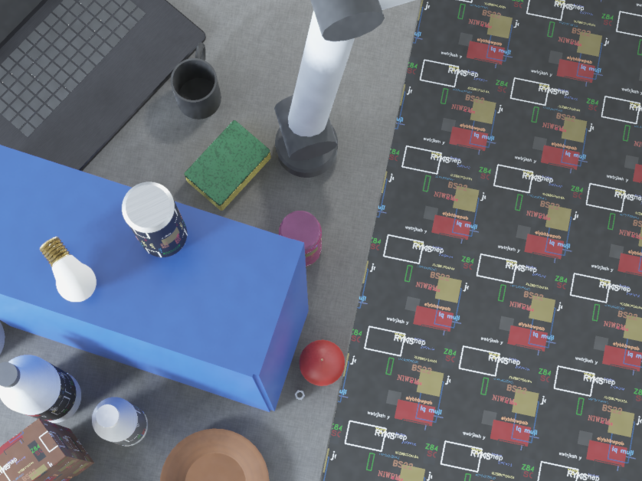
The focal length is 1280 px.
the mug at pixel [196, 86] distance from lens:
2 metres
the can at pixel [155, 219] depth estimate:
1.3 metres
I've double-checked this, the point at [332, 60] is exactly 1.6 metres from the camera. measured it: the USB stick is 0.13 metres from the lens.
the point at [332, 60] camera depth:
1.6 metres
